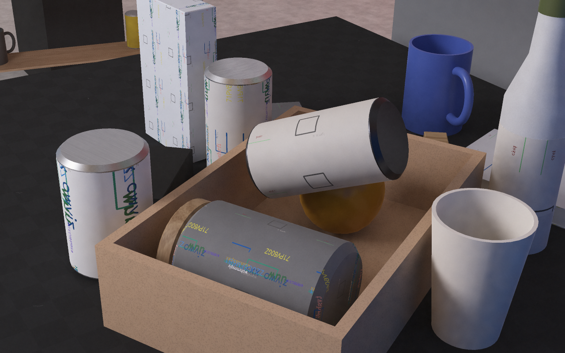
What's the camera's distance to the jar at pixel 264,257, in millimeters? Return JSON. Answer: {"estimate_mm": 552}
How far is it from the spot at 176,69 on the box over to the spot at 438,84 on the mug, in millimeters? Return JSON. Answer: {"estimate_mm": 294}
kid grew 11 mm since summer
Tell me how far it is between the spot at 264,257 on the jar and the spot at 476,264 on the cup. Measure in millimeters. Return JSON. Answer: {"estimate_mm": 147}
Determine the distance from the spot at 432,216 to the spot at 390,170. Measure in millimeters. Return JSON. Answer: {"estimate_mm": 57}
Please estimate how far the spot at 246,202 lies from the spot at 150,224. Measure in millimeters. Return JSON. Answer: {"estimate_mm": 149}
